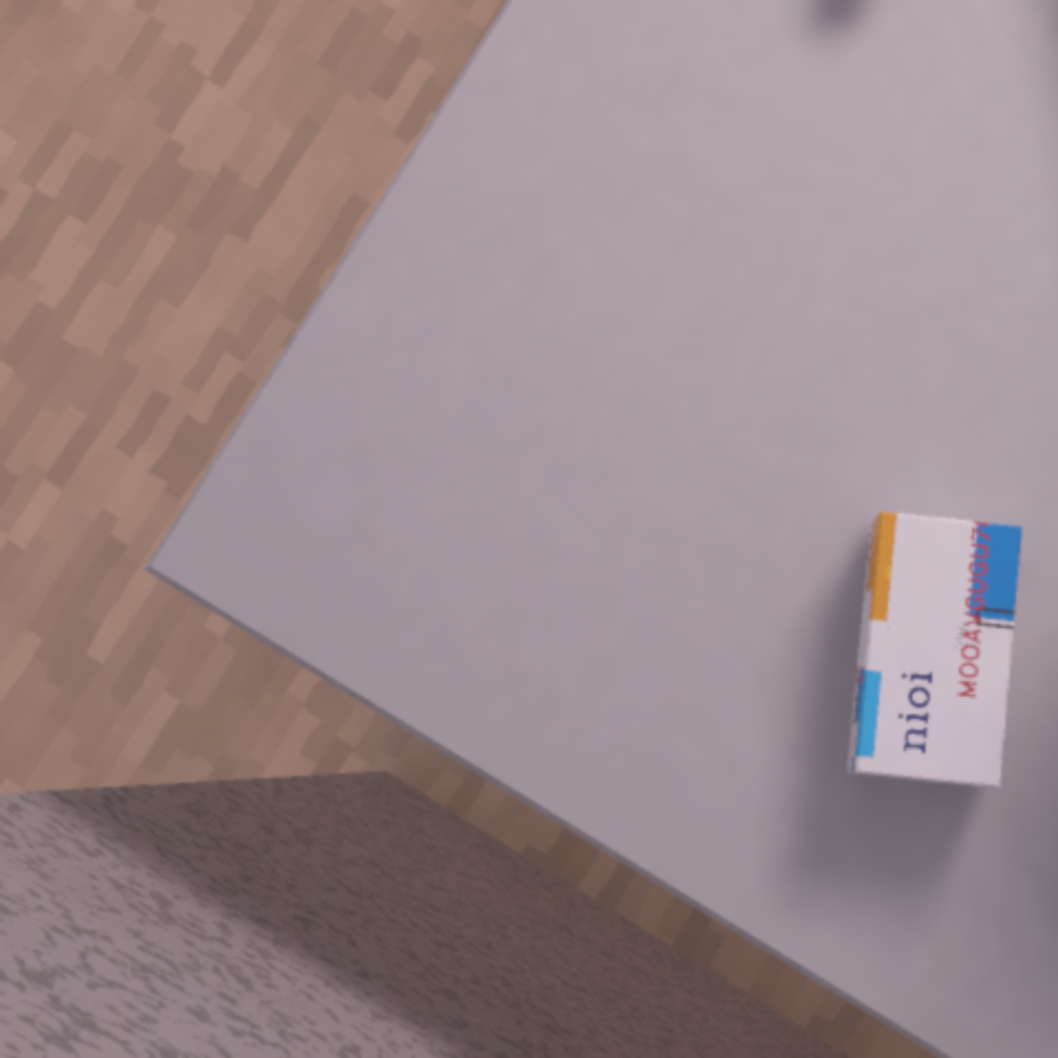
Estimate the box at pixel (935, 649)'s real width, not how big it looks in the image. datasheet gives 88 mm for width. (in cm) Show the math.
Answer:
Physical size ≈ 8.8 cm (from the question)
No estimate is needed, so the answer is 8.8 cm.
